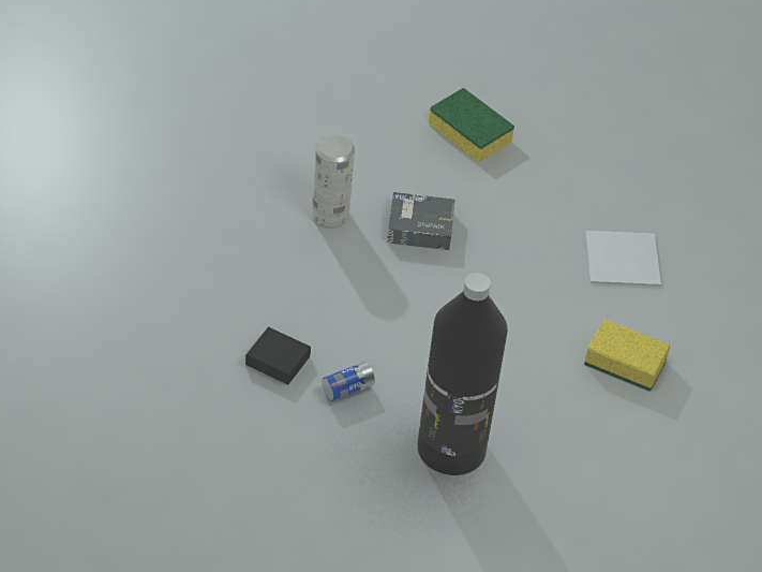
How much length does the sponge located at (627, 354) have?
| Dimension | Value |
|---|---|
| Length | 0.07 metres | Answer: 0.07 metres
